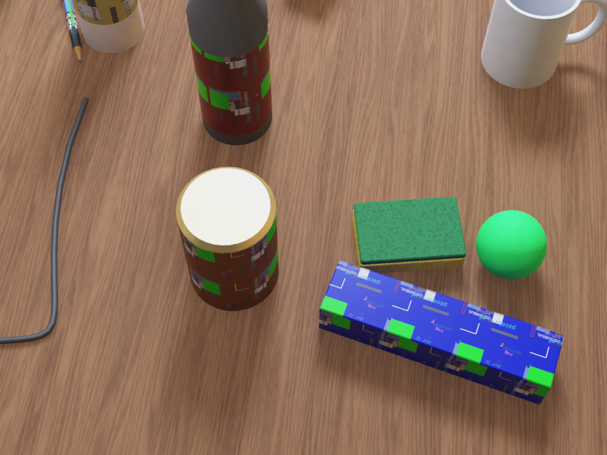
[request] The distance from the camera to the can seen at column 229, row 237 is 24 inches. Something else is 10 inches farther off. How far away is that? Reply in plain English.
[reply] It works out to 34 inches.
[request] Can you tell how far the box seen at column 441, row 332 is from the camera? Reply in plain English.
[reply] In camera coordinates, the box seen at column 441, row 332 has a depth of 25 inches.
